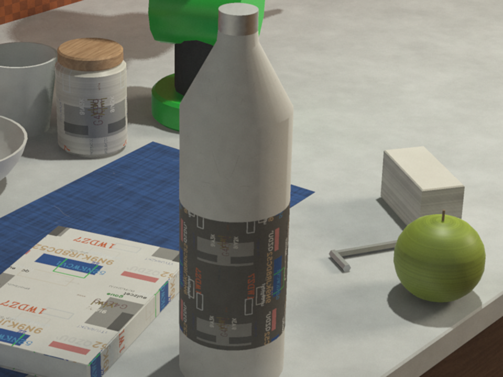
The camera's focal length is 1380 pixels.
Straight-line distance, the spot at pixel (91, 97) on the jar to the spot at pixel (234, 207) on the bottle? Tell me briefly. Close to 49.1 cm.
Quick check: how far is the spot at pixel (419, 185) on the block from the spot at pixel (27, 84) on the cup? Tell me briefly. Roughly 47 cm in a straight line.
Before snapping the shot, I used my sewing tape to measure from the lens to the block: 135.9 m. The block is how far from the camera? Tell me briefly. 135.9 m can't be right. It looks like about 135.9 cm.
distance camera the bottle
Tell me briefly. The camera is 104.8 cm from the bottle.
